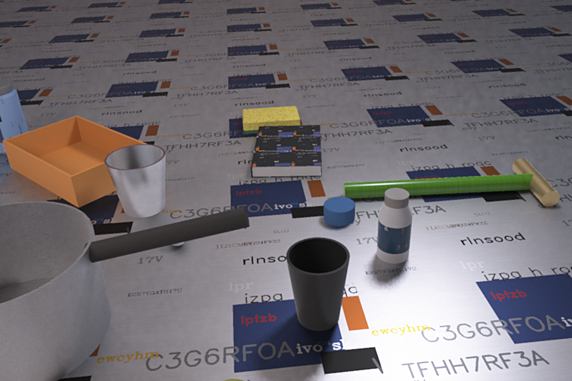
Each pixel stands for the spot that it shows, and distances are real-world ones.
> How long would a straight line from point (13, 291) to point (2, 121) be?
Around 46.3 cm.
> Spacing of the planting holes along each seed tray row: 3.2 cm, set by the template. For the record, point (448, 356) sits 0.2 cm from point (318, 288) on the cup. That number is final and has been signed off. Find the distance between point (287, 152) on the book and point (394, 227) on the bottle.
Around 33.3 cm.
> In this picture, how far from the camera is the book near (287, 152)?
Around 96.5 cm.
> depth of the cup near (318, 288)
Around 56.8 cm.
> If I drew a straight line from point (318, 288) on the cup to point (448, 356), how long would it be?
0.2 cm can't be right. It looks like about 15.3 cm.
